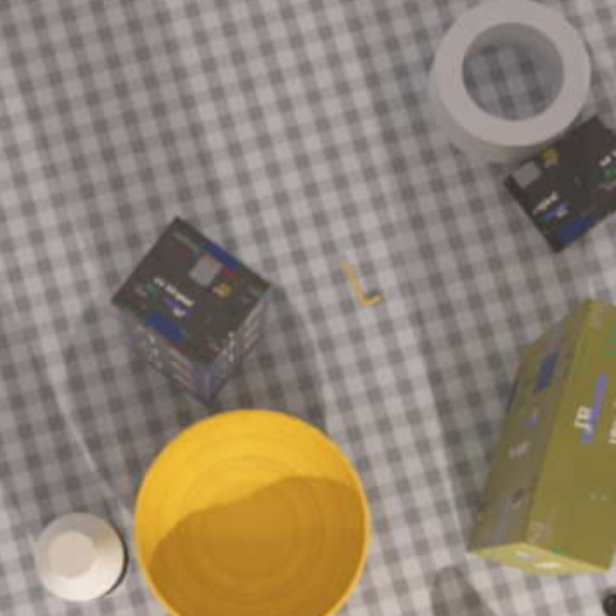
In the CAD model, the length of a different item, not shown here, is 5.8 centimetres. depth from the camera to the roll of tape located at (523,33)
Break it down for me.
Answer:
True span ≈ 11.1 cm
Opposite edges: (447, 34), (567, 125)
Span in pixels = √((567 - 447)² + (125 - 34)²) = 151 px
Focal length ≈ 1600 px
Depth = focal length · true span / span in pixels = 1600 · 11.1 / 151 = 117.6 cm
